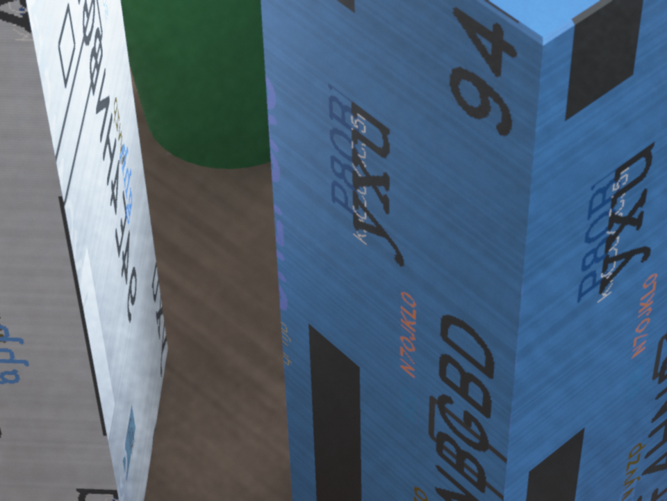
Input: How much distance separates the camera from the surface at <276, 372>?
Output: The depth is 52 centimeters.
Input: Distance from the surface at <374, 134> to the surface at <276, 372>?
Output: About 18 centimeters.
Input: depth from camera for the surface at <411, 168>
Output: Around 34 centimeters.
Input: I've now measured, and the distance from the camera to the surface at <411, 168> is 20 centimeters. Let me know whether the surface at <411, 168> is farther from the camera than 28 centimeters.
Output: no
